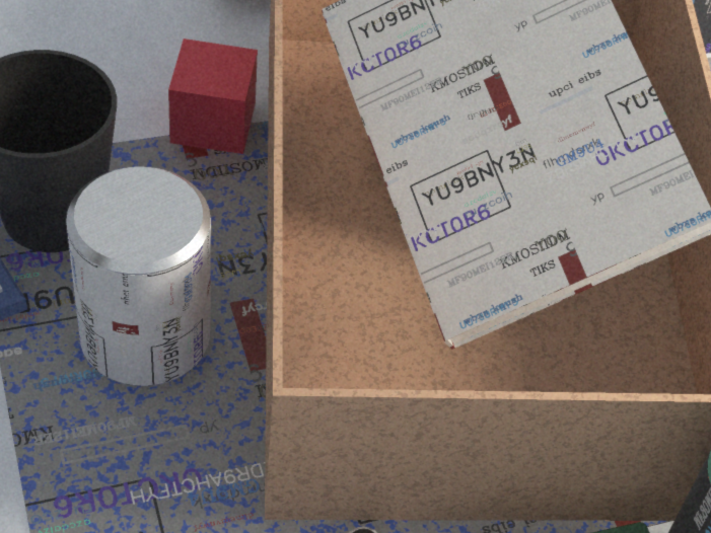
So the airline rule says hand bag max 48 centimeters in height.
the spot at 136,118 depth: 95.5 centimeters
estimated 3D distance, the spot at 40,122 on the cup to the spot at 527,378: 33.1 centimeters
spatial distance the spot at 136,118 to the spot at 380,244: 18.9 centimeters
